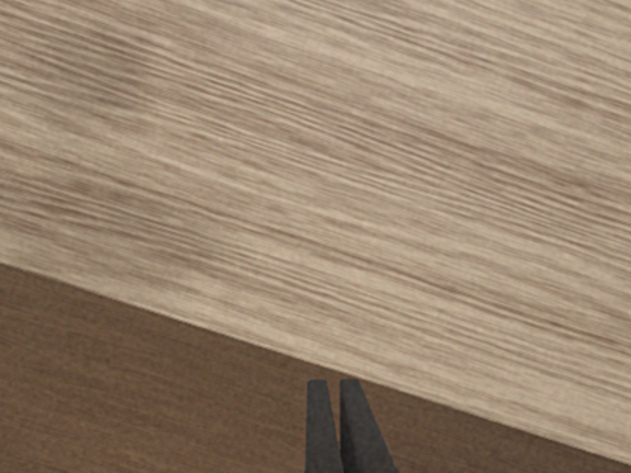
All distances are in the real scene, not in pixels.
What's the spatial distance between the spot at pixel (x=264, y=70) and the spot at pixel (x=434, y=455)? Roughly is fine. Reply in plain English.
About 47 inches.
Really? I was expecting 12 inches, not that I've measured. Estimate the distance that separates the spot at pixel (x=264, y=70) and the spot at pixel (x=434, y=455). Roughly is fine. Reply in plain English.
My estimate is 47 inches.
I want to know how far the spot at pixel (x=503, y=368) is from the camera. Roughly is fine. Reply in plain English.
Roughly 14 inches from the viewpoint.
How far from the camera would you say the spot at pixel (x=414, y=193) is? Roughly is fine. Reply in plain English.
Around 12 inches.
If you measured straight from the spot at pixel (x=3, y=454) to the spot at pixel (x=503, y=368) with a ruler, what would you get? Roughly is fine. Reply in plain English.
~50 inches
